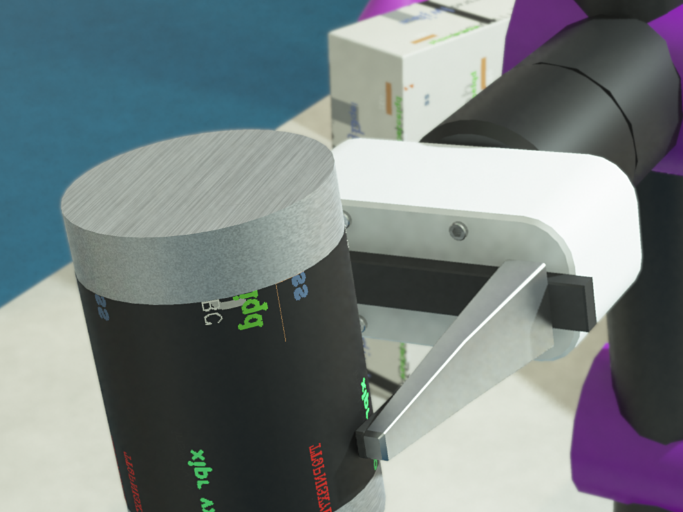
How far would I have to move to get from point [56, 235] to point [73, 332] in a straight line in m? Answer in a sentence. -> That's roughly 1.796 meters.
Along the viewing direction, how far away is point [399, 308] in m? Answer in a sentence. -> Its depth is about 0.473 meters.
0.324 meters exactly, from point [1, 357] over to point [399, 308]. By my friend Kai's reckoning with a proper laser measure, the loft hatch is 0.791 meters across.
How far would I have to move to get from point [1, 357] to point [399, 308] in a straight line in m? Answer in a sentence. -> The stated value is 0.324 meters.
